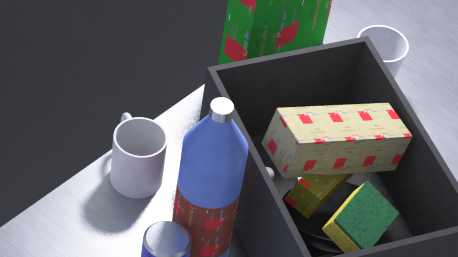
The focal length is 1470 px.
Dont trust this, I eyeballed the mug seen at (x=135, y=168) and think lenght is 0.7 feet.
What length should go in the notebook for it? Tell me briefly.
0.4 feet.
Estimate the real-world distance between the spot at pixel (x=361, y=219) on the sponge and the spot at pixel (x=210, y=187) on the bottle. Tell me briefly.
About 0.7 feet, straight-line.
